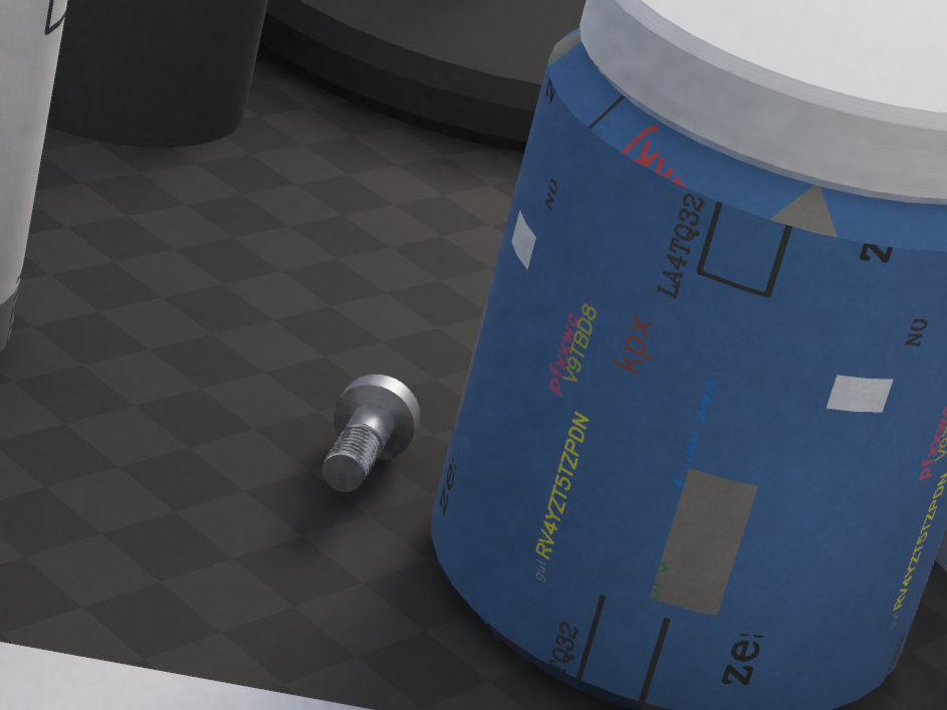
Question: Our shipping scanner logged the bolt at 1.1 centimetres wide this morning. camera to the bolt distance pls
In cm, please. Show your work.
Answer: Actual size: about 1.1 cm (given)
Endpoints: (333, 415), (399, 454)
Apparent size = sqrt((399 - 333)^2 + (454 - 415)^2) = 77 px
Focal length: about 2580 px
Distance from the camera = focal length * actual size / apparent size = 2580 * 1.1 / 77 = 36.9 cm
